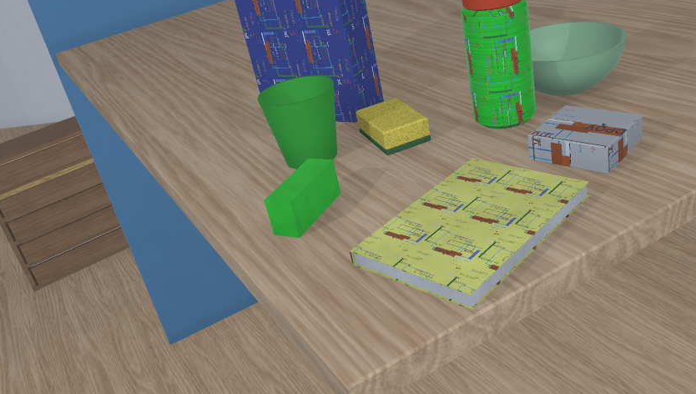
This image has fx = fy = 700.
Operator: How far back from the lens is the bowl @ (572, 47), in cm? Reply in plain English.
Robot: The distance from the camera to the bowl @ (572, 47) is 88.6 centimetres.
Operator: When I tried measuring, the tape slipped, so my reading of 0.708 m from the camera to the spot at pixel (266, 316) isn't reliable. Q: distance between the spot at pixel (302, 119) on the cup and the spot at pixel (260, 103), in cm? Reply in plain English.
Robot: A string stretched from the spot at pixel (302, 119) on the cup to the spot at pixel (260, 103) would measure 5.2 centimetres.
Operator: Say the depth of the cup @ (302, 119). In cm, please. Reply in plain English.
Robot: Seen from the camera, the cup @ (302, 119) lies at a depth of 75.4 centimetres.
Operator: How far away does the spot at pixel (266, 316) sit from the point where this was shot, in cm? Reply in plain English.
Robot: Along the camera's viewing axis, the spot at pixel (266, 316) is 201.2 centimetres out.
